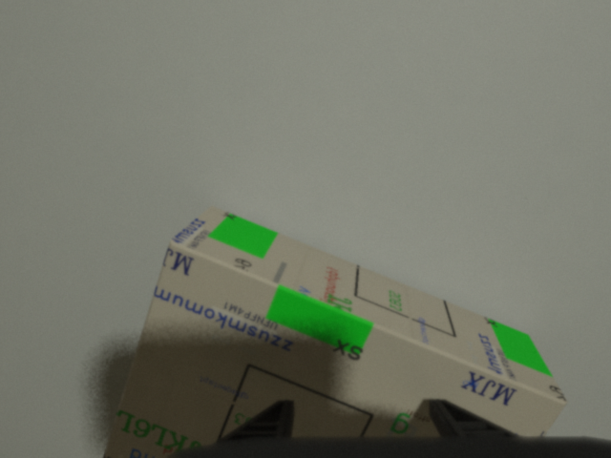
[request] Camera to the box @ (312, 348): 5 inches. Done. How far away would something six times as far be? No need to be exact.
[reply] 30 inches
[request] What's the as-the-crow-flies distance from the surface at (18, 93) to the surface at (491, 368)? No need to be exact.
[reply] about 6 inches
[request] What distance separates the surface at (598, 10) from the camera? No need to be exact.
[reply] about 5 inches
